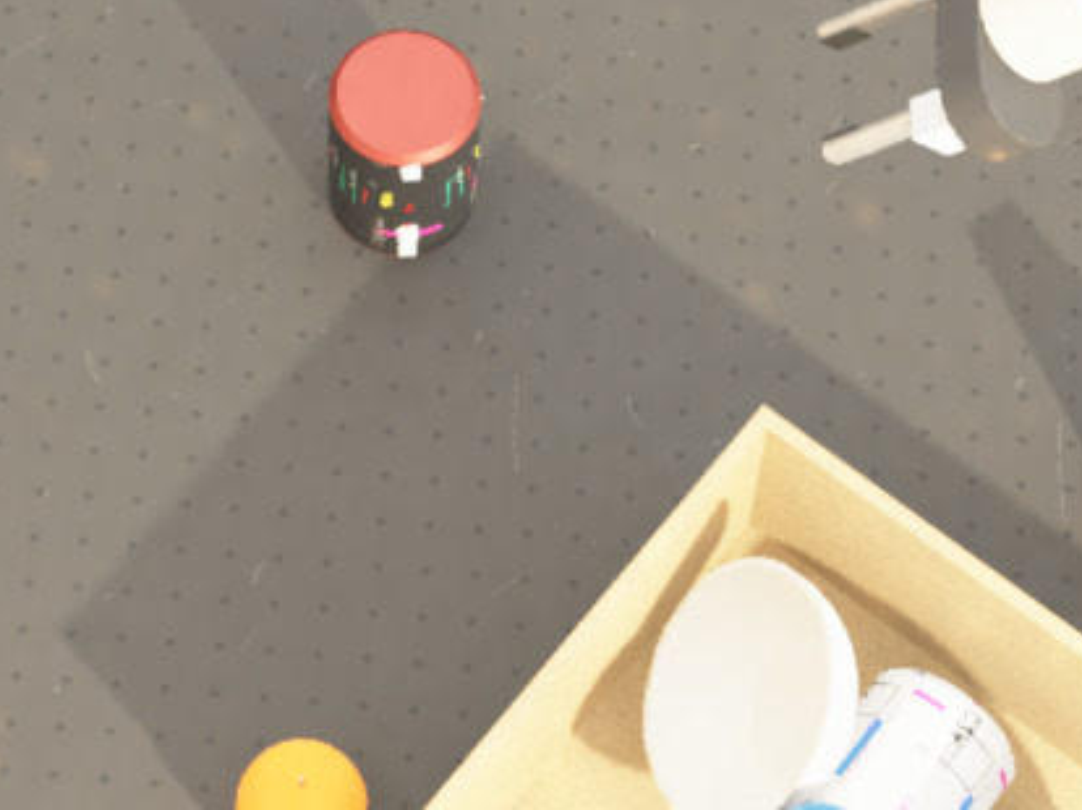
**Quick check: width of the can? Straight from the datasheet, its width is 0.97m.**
0.97m can't be right. It looks like about 0.07m.

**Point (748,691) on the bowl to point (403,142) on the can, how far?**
around 0.31m

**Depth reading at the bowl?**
around 2.44m

